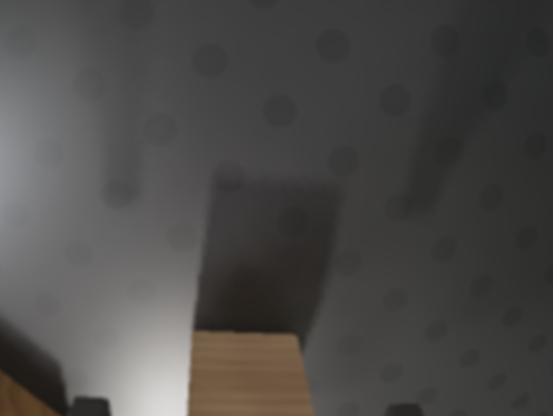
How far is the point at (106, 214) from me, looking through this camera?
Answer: 117mm
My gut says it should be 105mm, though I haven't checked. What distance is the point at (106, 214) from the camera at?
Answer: 117mm
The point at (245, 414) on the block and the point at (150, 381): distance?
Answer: 47mm
